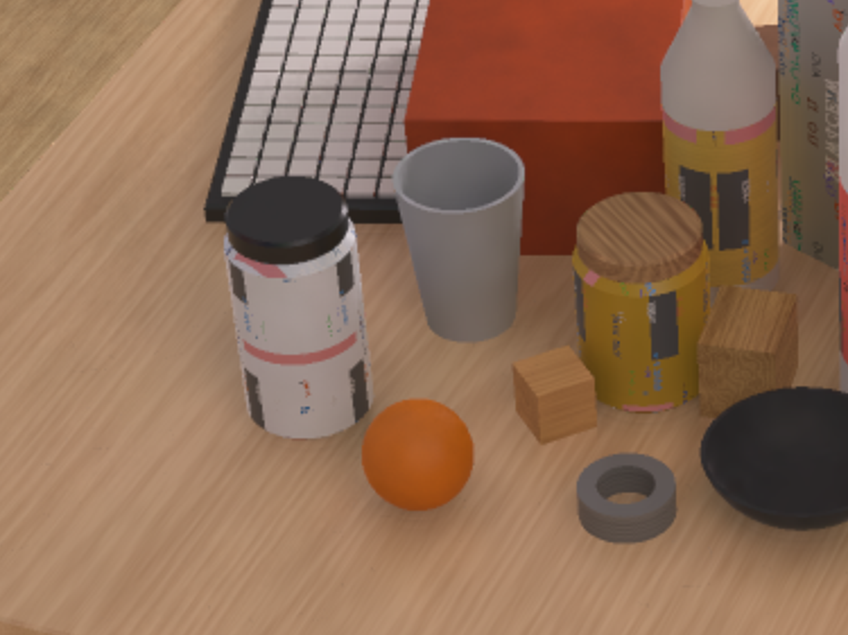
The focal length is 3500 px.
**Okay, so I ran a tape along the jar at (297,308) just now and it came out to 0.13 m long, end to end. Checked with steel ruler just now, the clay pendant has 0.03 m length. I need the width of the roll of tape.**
about 0.05 m

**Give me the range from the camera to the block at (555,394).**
about 1.72 m

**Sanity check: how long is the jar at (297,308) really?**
0.13 m

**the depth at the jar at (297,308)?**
about 1.68 m

